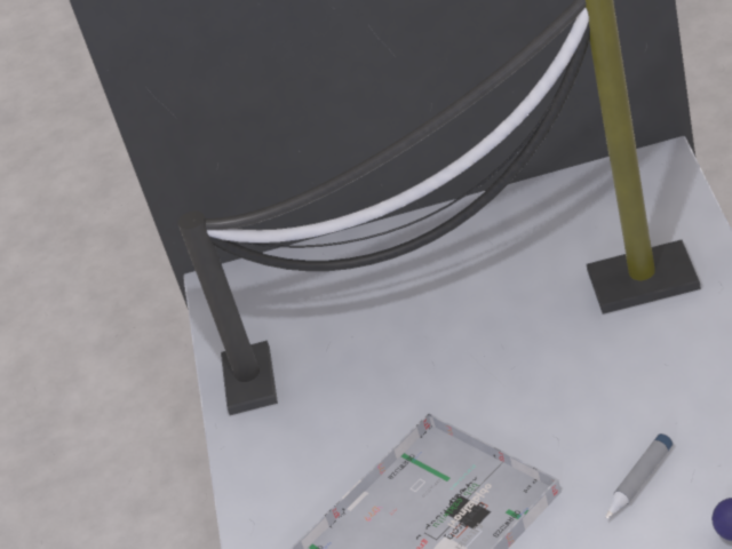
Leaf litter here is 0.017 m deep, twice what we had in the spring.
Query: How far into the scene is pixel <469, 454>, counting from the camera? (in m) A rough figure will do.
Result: 2
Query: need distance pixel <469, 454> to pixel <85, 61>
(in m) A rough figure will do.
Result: 2.6
